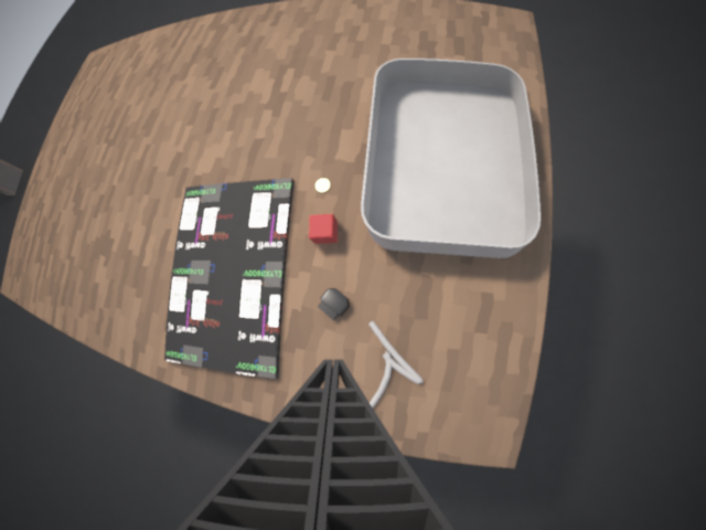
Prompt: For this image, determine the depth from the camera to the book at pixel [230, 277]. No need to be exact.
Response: ~42 cm

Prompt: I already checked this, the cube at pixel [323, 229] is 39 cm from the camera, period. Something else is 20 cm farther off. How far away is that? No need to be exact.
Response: 59 cm

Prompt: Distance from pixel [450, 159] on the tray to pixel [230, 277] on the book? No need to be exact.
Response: ~31 cm

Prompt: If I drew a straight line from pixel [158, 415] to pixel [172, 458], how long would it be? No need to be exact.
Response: ~20 cm

